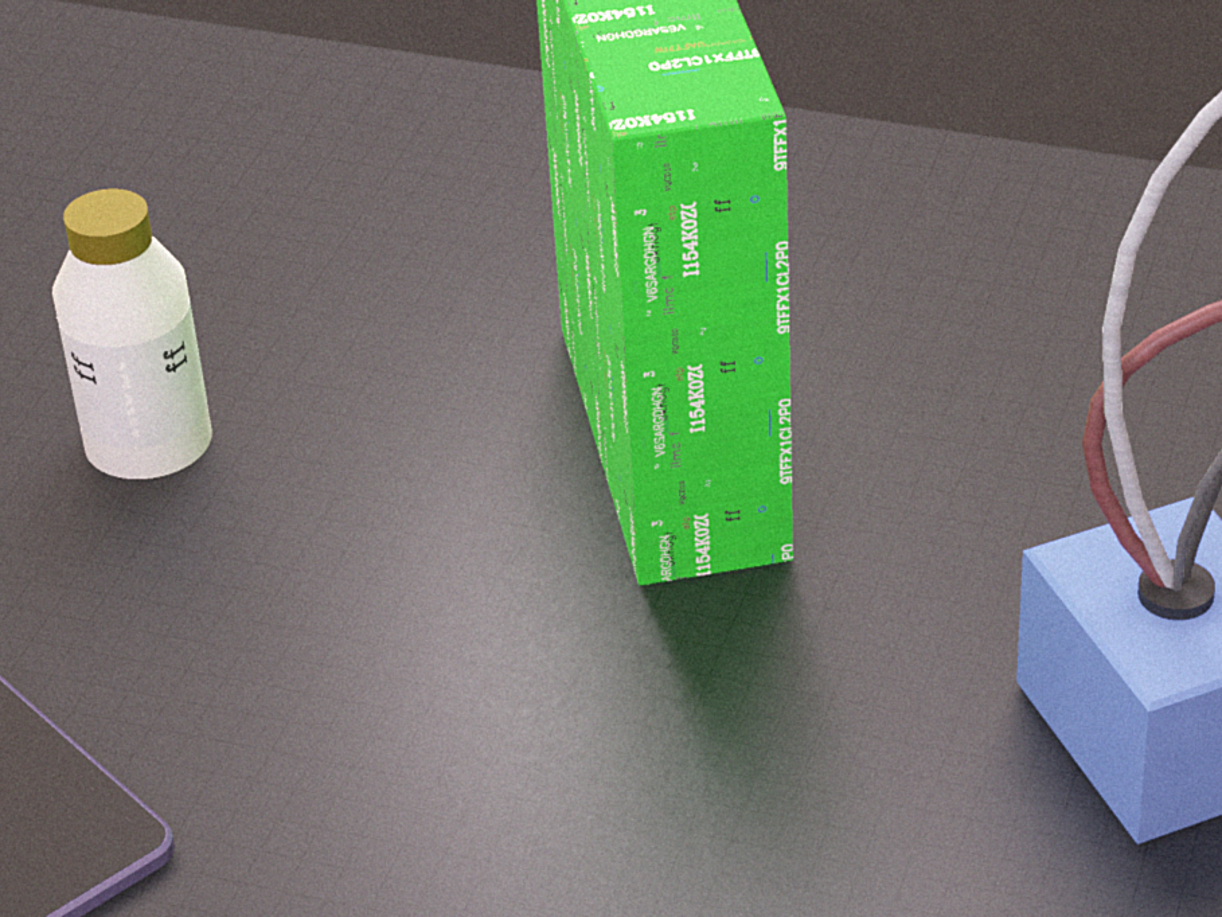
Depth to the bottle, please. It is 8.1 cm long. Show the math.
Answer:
Real span ≈ 8.1 cm (from the question)
Edges: (101, 190), (154, 476)
Span in pixels = √((154 - 101)² + (476 - 190)²) = 291 px
Focal length ≈ 3110 px
Distance from the camera = focal length × real span / span in pixels = 3110 × 8.1 / 291 = 86.6 cm
